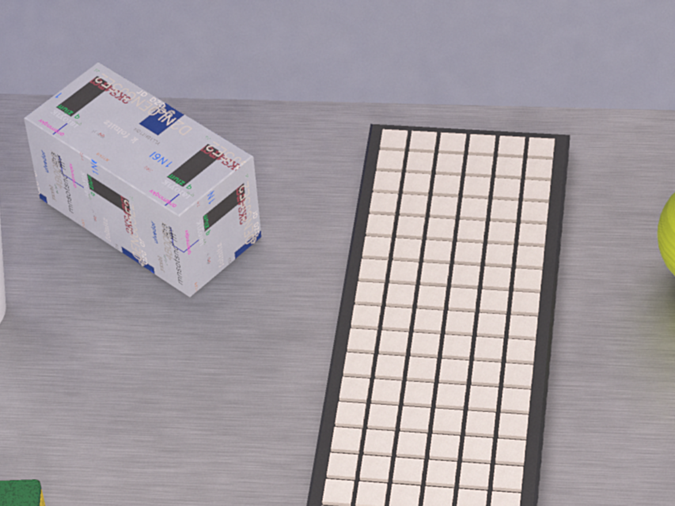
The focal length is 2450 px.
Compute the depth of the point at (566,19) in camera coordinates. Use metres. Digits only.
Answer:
2.89
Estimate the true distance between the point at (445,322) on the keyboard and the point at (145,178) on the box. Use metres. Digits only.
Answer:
0.2
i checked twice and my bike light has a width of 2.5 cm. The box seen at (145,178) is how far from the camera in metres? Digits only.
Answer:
1.49
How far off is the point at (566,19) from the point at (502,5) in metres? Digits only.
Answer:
0.08
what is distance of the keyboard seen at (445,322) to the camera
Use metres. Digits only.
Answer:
1.48
